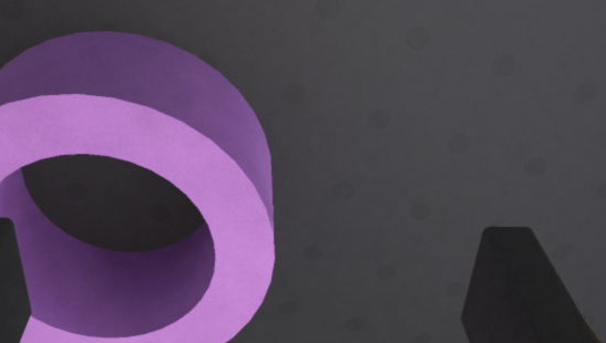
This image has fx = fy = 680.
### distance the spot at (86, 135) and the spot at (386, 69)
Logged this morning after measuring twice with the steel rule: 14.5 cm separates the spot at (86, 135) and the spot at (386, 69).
14.5 cm

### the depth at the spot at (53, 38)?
30.9 cm

